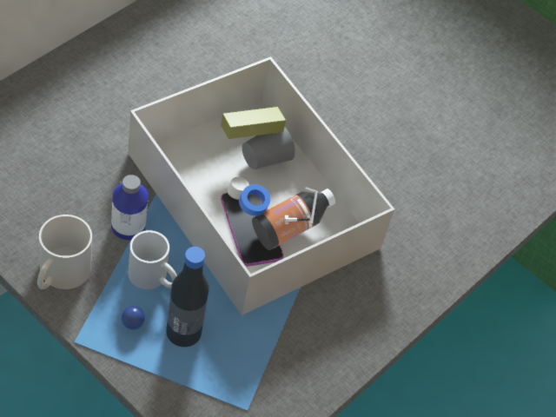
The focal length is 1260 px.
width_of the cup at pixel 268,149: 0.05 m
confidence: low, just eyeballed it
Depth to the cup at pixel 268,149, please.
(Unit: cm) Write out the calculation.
Real size: about 5.6 cm
Edges: (264, 135), (272, 164)
Apparent size = sqrt((272 - 264)^2 + (164 - 135)^2) = 30 px
Distance from the camera = focal length * real size / apparent size = 1260 * 5.6 / 30 = 235.2 cm
